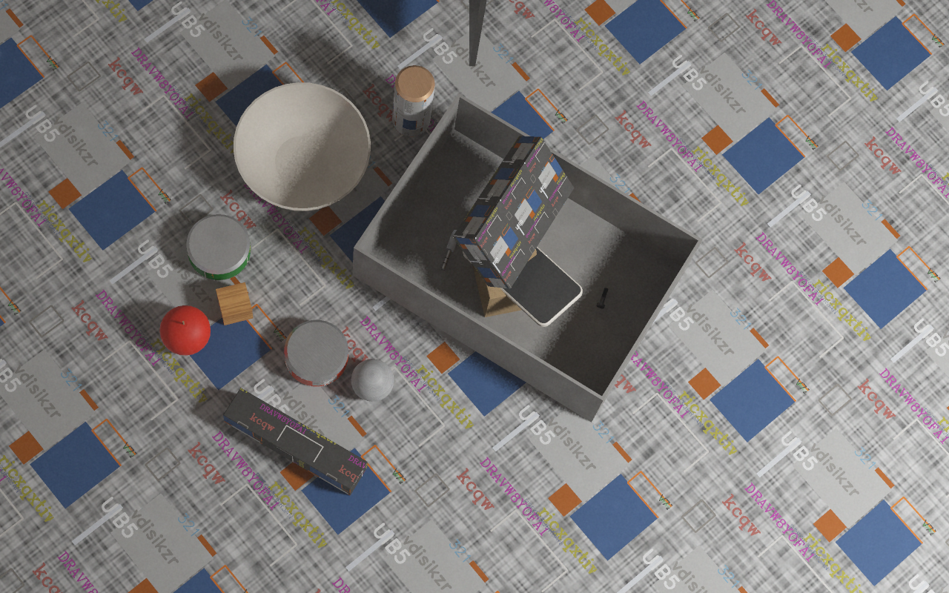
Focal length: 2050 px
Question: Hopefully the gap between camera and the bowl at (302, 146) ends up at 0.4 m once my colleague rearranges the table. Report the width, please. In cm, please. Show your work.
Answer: Distance from the camera ≈ 278.6 cm
Edges: (255, 193), (348, 100)
Apparent span = √((348 - 255)² + (193 - 100)²) = 132 px
Physical span = distance from the camera × apparent span / focal length = 278.6 × 132 / 2050 = 17.9 cm
